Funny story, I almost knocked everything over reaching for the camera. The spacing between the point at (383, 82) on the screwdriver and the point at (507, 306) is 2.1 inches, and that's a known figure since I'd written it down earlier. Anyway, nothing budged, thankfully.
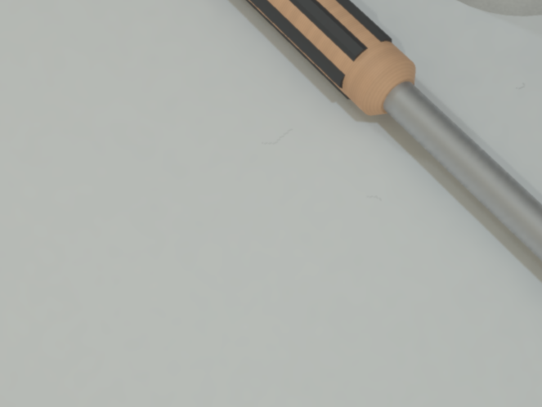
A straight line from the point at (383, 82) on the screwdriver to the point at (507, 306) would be 2.1 inches long.
